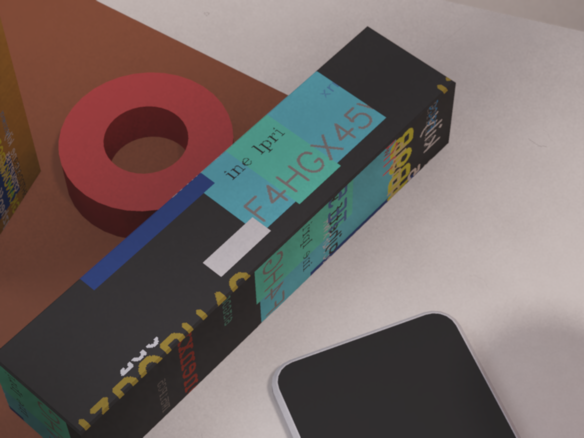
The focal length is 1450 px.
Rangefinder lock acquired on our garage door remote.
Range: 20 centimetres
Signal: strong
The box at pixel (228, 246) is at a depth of 50 centimetres.
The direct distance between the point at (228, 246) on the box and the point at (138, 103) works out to 9 centimetres.
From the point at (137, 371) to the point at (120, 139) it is 13 centimetres.
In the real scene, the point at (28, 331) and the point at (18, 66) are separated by 15 centimetres, point to point.
